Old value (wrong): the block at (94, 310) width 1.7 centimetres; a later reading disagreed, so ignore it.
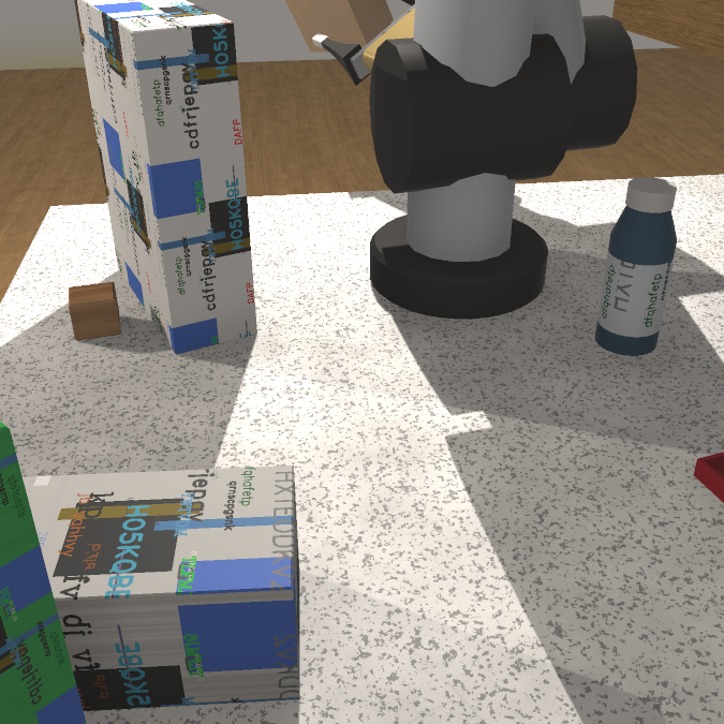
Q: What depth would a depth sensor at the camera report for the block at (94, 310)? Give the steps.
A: Actual size: about 3.3 cm
Edge pixels: (69, 314), (117, 307)
Size in pixels = sqrt((117 - 69)^2 + (314 - 307)^2) = 49 px
Focal length: about 870 px
Depth = focal length * actual size / size in pixels = 870 * 3.3 / 49 = 58.6 cm
